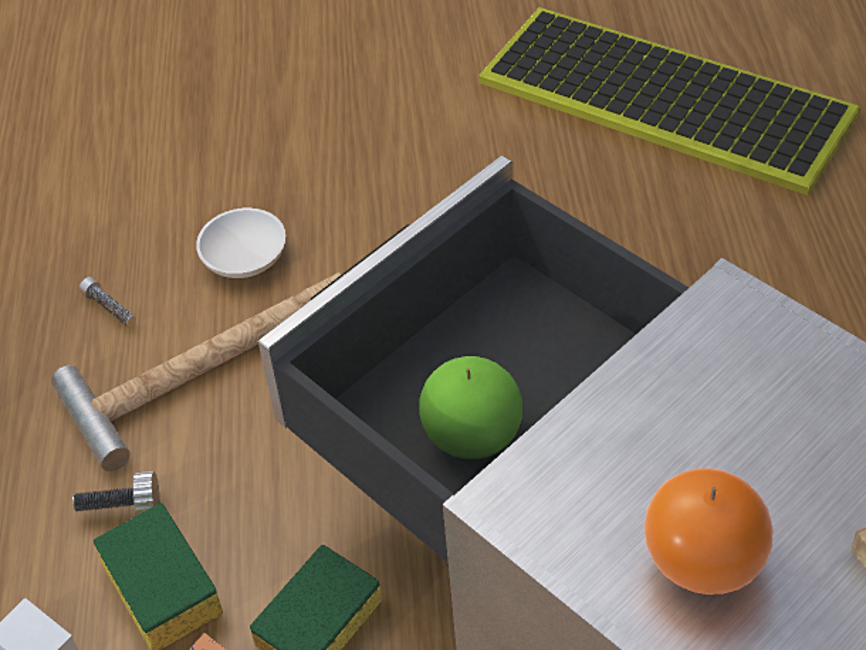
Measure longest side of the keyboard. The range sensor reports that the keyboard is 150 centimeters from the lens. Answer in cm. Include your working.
Depth = 150.0 cm (your figure)
Edge pixels: (508, 42), (835, 151)
Apparent size = √((835 - 508)² + (151 - 42)²) = 345 px
Focal length ≈ 1470 px
True size = depth × apparent size / focal length = 150.0 × 345 / 1470 = 35.2 cm
